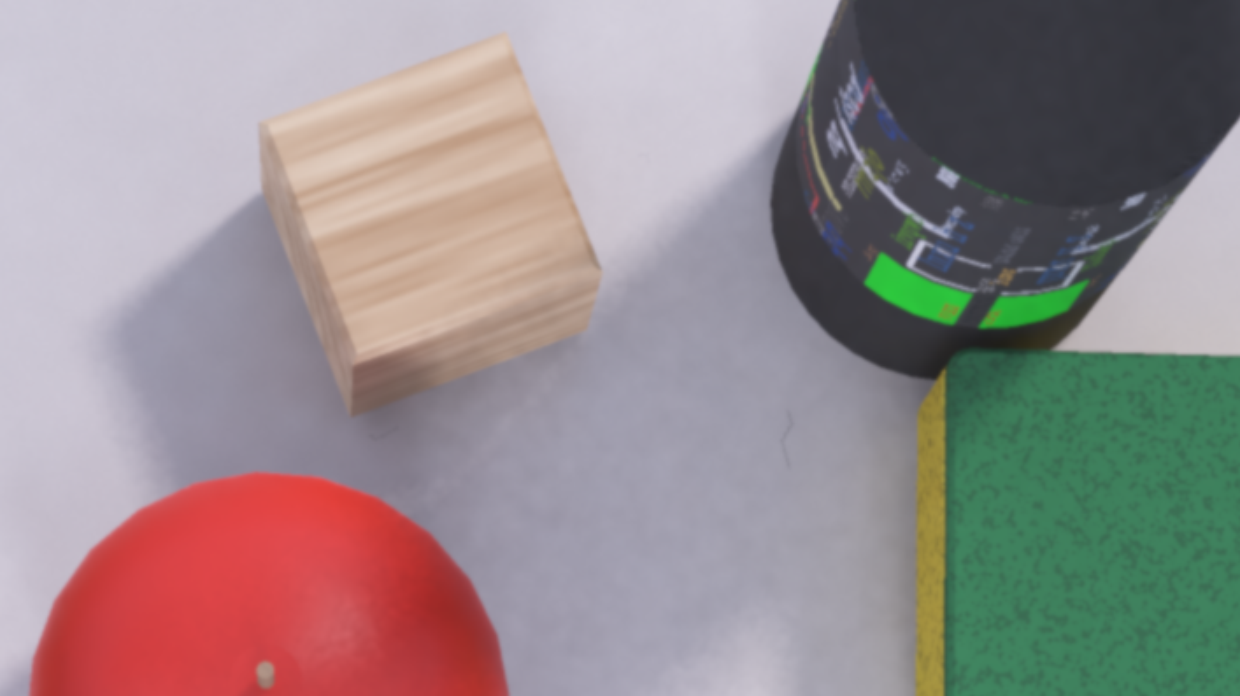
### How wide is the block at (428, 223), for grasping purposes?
47 mm

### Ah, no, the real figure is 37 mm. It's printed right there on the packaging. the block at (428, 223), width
37 mm

